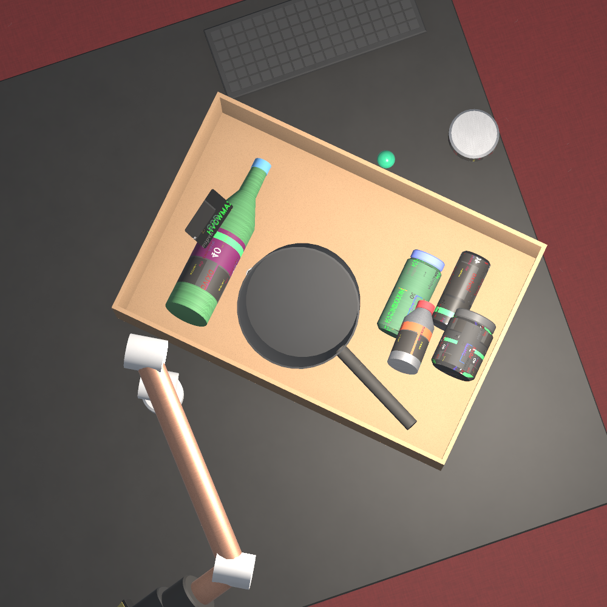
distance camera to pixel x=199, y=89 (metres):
4.41
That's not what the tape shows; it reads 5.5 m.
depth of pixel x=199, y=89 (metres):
5.5
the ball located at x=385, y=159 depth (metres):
5.44
